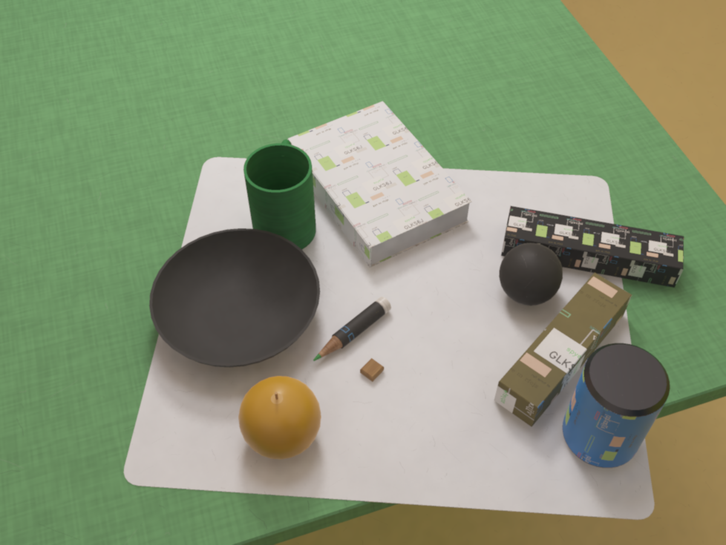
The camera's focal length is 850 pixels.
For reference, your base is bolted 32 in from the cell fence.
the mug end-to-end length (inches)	4
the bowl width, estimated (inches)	6.9
